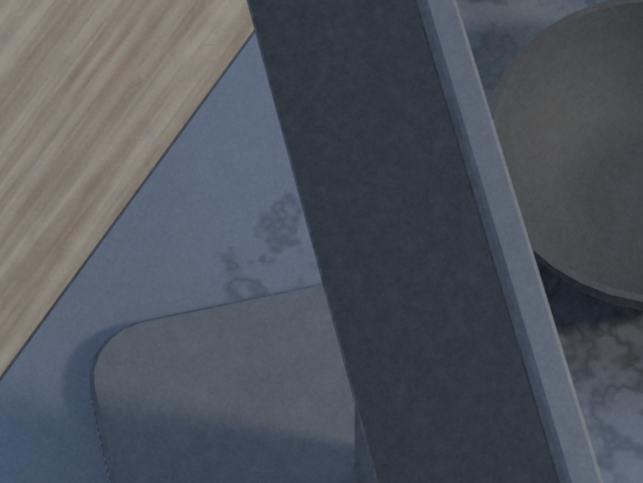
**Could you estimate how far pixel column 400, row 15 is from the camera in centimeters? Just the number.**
86.6

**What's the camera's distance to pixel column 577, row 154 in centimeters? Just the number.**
136.5

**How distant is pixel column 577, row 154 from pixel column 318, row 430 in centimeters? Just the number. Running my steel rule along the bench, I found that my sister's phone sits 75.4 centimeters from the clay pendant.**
16.2

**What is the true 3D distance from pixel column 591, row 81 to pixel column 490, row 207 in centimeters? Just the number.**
57.5

